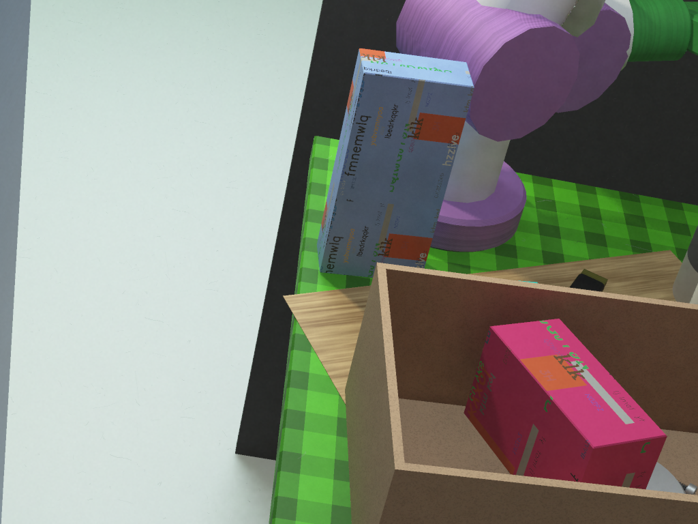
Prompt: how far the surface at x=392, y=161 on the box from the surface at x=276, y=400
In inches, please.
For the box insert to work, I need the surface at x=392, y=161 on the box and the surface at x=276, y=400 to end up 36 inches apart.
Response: About 30.1 inches apart.

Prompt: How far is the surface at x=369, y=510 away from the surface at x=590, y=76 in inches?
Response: approx 22.7 inches

